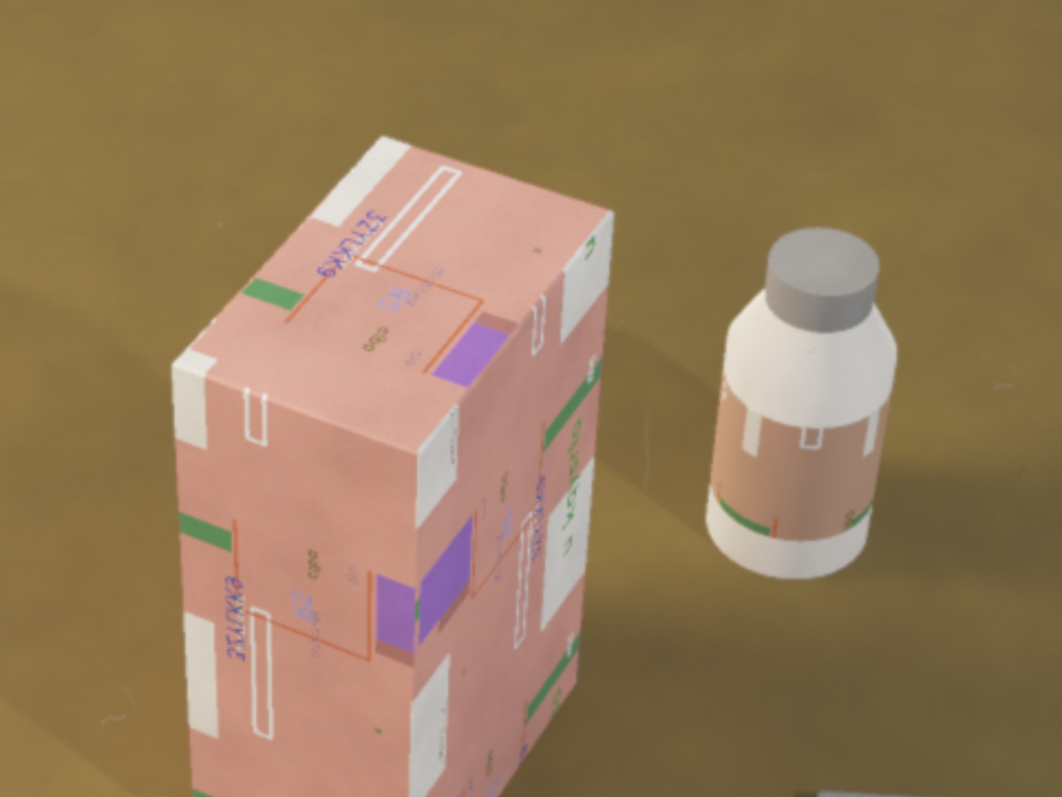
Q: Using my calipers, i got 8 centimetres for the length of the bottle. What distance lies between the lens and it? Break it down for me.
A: Real size = 8.0 cm, as given
Edges: (783, 577), (826, 227)
Apparent size = sqrt((826 - 783)^2 + (577 - 227)^2) = 353 px
Focal length: about 2990 px
Depth = focal length * real size / apparent size = 2990 * 8.0 / 353 = 67.8 cm
